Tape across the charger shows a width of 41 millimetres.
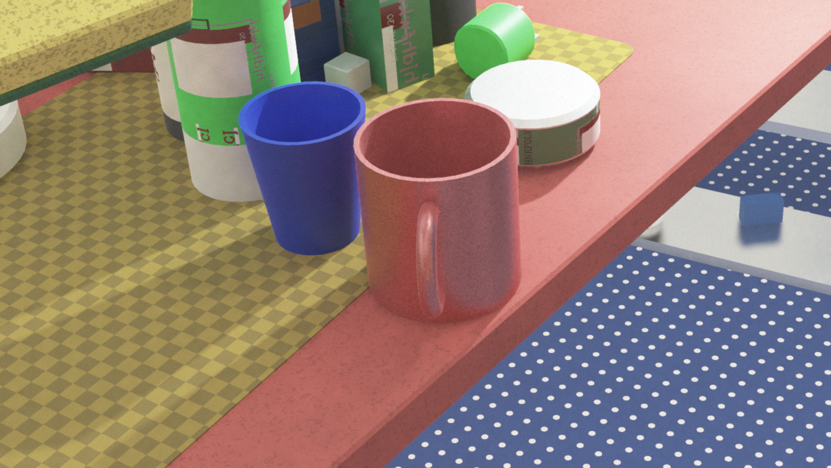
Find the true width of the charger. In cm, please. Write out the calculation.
True size = 4.1 cm (given)
There's nothing to calculate: the width is 4.1 cm.
